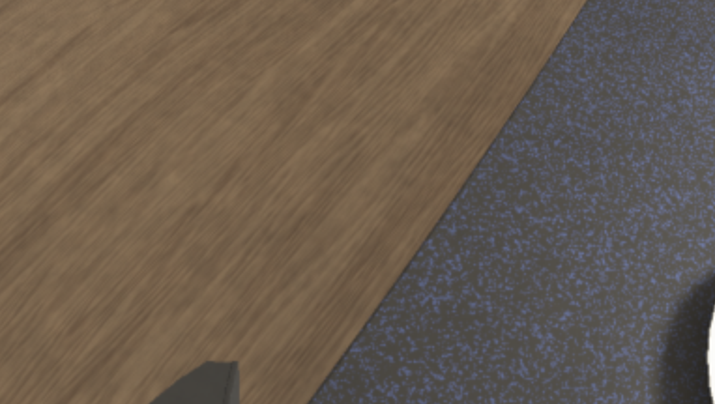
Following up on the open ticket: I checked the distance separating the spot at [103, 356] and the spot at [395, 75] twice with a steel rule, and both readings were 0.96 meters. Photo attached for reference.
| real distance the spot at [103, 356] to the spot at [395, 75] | 0.96 meters |
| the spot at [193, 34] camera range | 1.762 meters |
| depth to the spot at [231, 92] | 1.621 meters |
